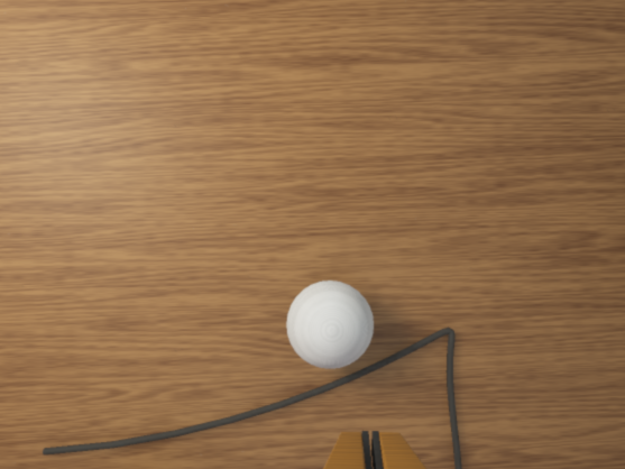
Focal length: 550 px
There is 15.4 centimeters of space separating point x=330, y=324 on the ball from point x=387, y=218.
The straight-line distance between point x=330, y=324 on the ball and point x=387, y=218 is 15.4 centimeters.
